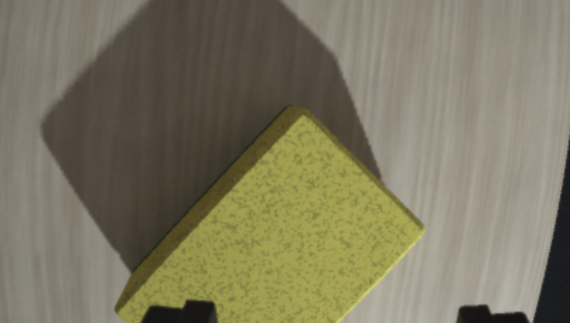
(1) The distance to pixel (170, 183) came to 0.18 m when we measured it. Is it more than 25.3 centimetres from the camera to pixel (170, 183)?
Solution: No.
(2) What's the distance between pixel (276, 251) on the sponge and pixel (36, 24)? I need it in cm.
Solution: 12.7 centimetres.
